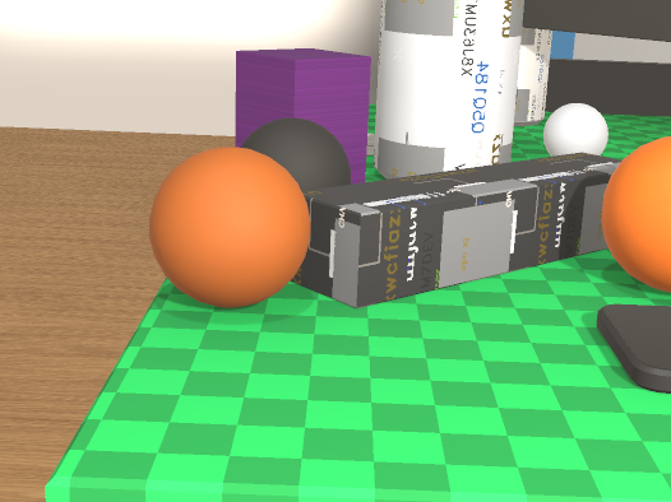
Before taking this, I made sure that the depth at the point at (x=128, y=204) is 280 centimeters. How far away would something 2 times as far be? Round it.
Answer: 560 centimeters
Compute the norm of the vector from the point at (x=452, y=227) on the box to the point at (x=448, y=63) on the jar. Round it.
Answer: approx. 15 centimeters
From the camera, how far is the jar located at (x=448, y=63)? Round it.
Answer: approx. 47 centimeters
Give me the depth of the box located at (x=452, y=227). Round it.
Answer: approx. 34 centimeters
